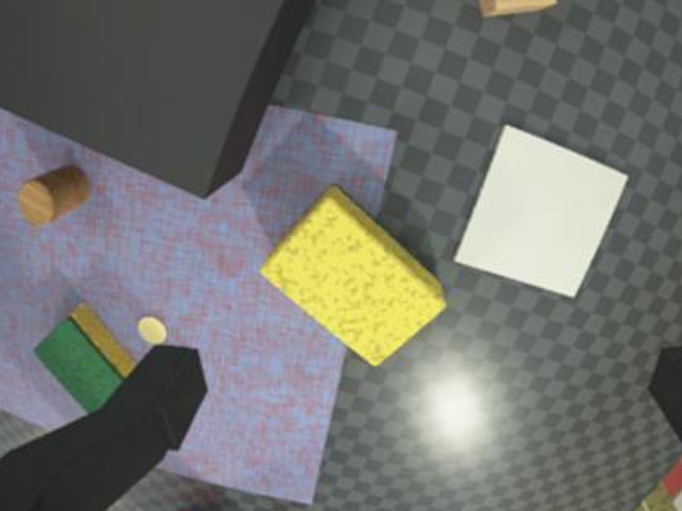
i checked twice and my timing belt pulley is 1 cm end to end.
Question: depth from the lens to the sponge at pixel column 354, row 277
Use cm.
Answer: ~28.1 cm.

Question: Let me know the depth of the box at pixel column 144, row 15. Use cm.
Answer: ~20.2 cm.

